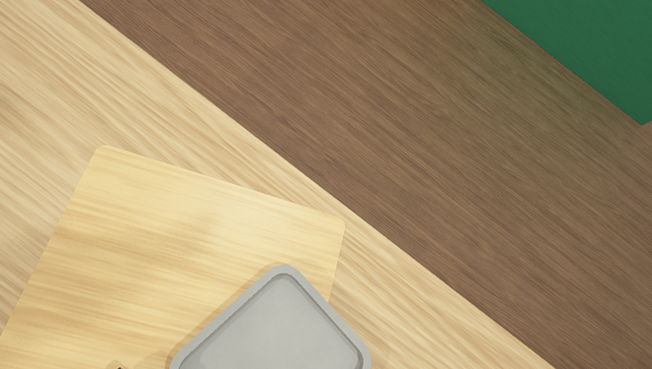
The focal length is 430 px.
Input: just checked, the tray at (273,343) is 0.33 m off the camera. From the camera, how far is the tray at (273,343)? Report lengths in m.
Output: 0.33 m, going by the figure you gave.
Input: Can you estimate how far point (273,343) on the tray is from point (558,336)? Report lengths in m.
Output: It comes to 1.028 m.
